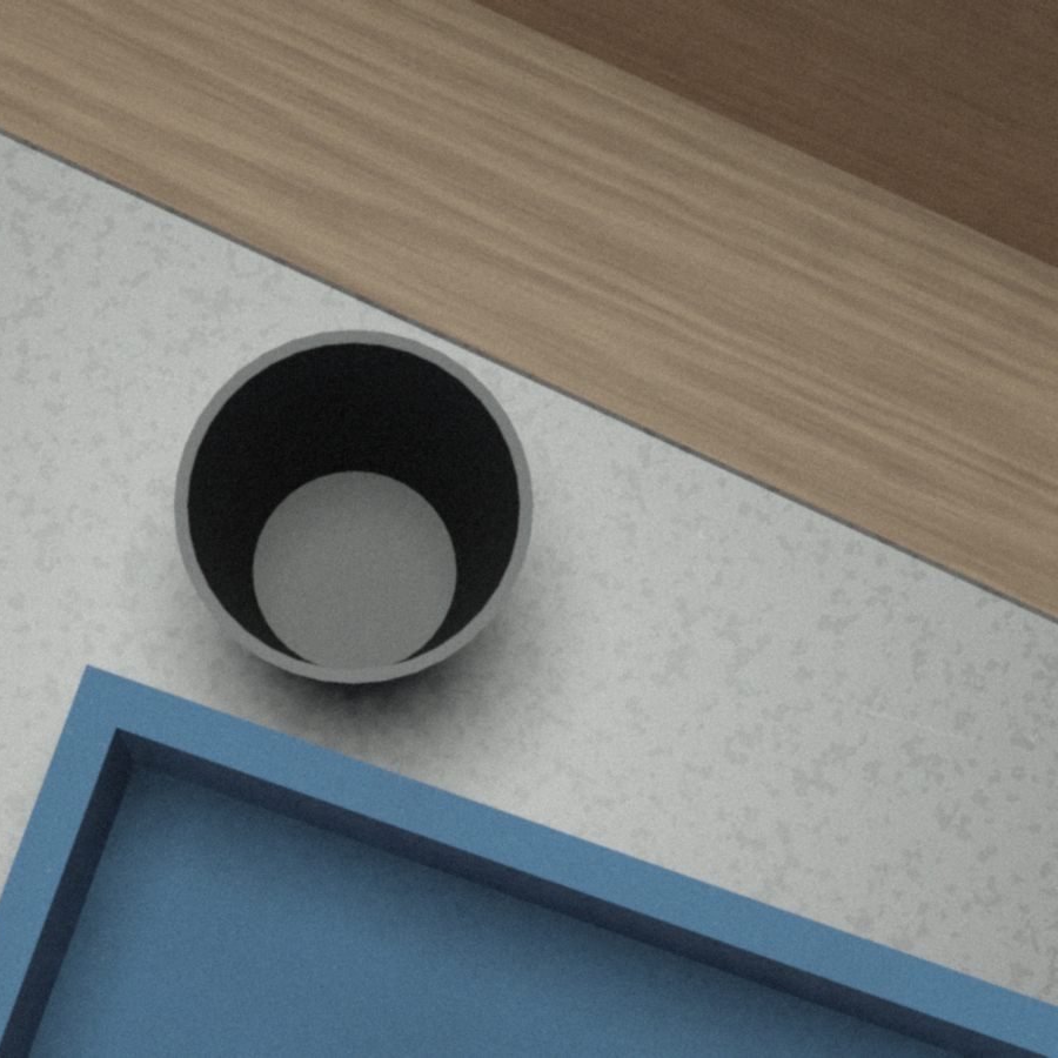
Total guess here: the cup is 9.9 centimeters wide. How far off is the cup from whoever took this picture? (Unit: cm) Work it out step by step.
Real size ≈ 8.0 cm
Opposite edges: (228, 380), (479, 631)
Size in pixels = √((479 − 228)² + (631 − 380)²) = 355 px
Focal length ≈ 3650 px
Distance = focal length × real size / size in pixels = 3650 × 8.0 / 355 = 82.3 cm
